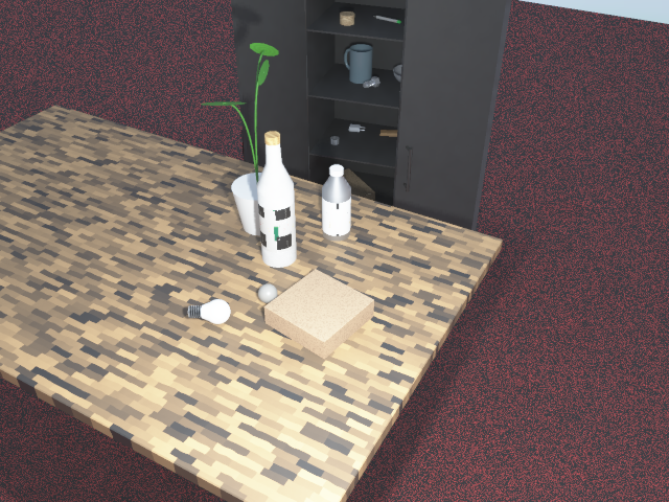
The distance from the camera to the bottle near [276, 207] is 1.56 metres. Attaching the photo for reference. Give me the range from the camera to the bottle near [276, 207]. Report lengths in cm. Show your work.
Distance from the camera ≈ 156.0 cm (given)
Answer: 156.0 cm
